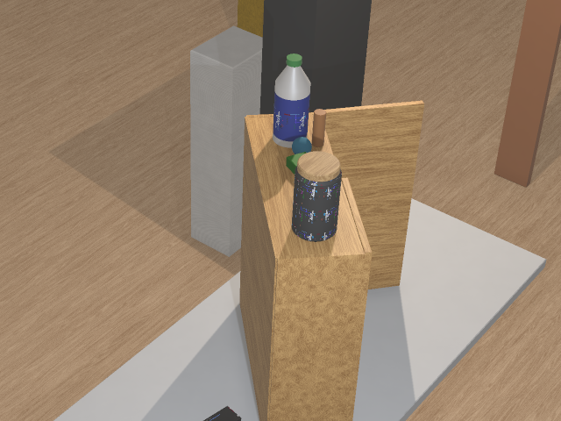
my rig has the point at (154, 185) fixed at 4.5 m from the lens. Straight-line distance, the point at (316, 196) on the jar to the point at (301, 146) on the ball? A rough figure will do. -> Around 0.3 m.
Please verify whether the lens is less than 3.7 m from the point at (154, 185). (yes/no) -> No.
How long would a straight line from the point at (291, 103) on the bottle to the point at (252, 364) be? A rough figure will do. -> Around 0.6 m.
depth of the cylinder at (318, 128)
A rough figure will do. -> Around 2.3 m.
